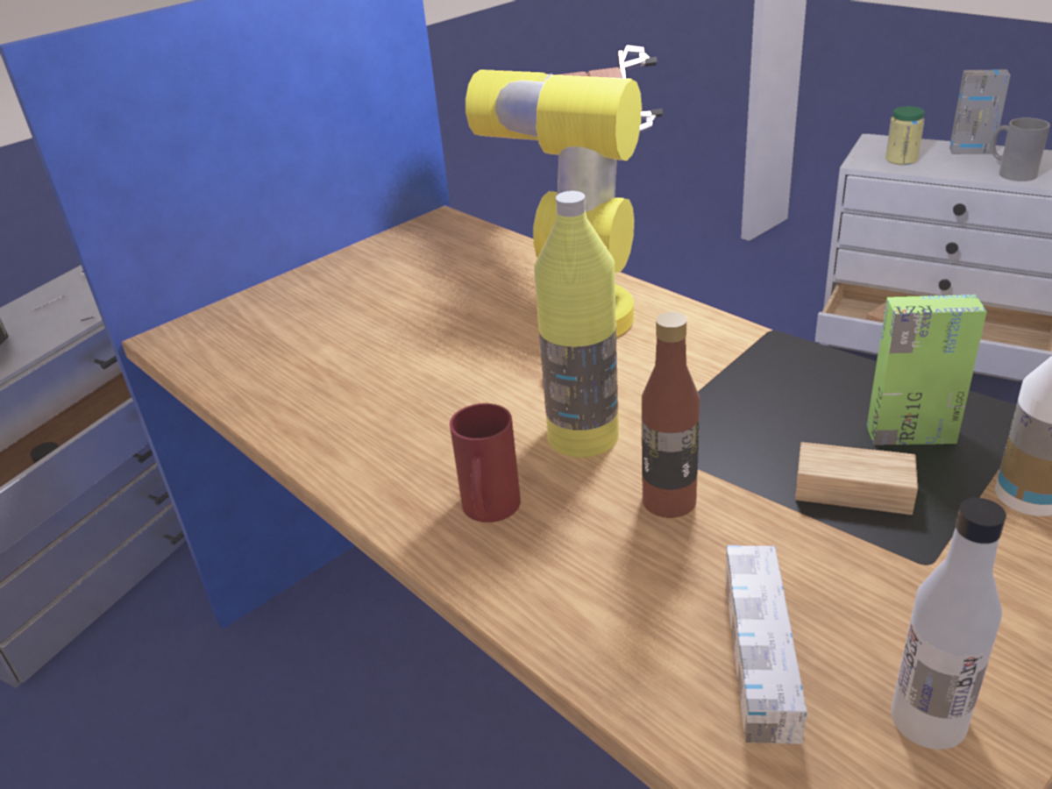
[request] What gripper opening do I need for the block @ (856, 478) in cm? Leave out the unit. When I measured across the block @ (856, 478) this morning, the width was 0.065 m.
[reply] 6.5
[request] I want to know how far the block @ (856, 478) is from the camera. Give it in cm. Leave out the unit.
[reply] 98.3
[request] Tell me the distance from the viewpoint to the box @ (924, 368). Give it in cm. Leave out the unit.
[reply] 102.2
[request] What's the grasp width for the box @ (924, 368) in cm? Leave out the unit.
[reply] 10.1
